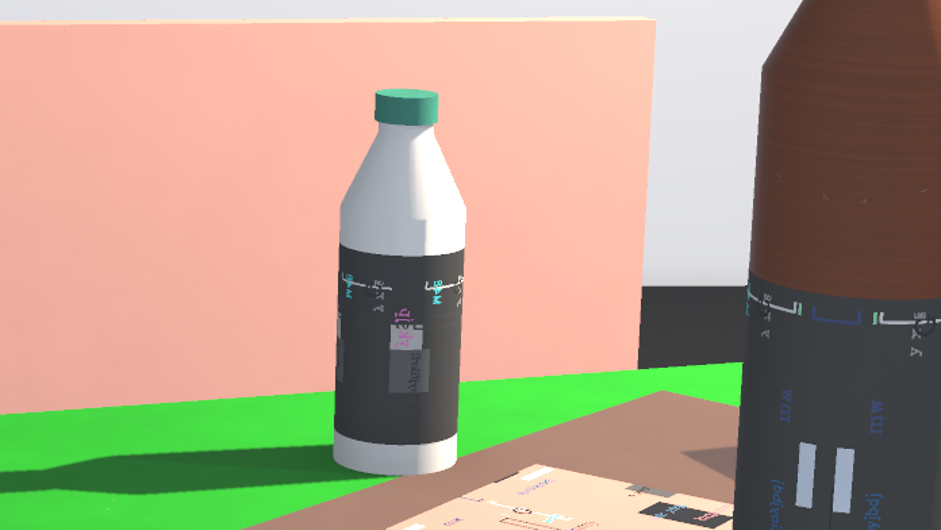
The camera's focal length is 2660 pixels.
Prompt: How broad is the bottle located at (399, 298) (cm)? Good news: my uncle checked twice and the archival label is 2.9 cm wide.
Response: 6 cm

